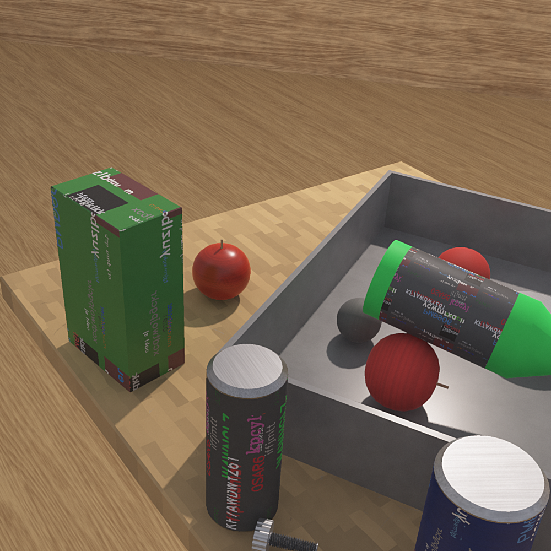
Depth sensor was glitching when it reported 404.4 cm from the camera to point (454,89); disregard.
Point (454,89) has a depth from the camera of 361.2 cm.
